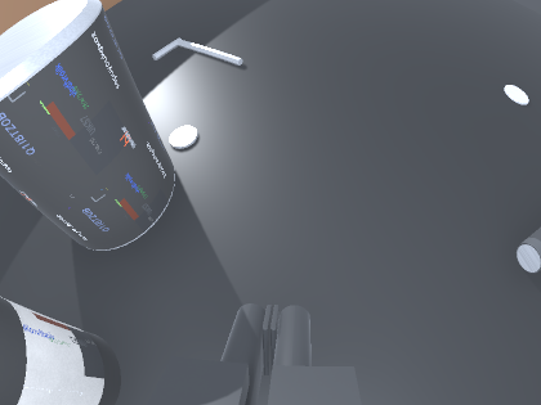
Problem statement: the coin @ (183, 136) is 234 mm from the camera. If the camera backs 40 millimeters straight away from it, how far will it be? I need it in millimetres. 274 millimeters
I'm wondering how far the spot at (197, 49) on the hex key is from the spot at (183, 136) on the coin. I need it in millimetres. 123 millimeters
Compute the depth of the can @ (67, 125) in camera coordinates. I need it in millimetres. 114 millimeters
